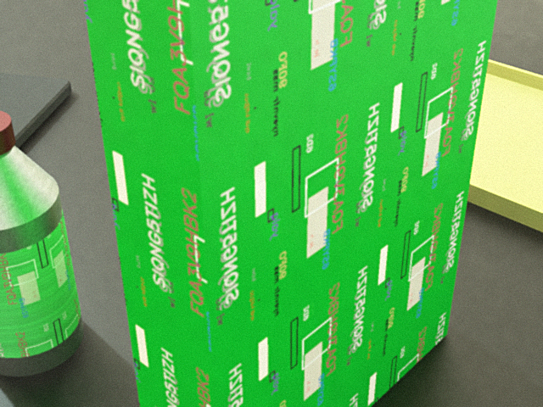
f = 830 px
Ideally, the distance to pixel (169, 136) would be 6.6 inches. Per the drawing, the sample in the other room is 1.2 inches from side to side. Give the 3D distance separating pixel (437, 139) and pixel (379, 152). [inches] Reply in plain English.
The distance from pixel (437, 139) to pixel (379, 152) is 2 inches.
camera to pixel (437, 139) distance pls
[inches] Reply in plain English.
Measured from the camera, pixel (437, 139) is 15.7 inches away.
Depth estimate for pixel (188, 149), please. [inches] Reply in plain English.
The distance from the camera to pixel (188, 149) is 10.8 inches.
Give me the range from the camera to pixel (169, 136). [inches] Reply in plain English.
Seen from the camera, pixel (169, 136) lies at a depth of 11 inches.
